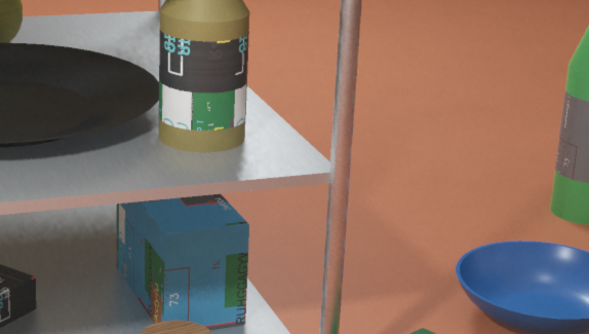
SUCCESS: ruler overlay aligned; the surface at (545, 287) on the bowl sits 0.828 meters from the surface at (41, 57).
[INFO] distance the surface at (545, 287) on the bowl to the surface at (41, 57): 0.828 meters.
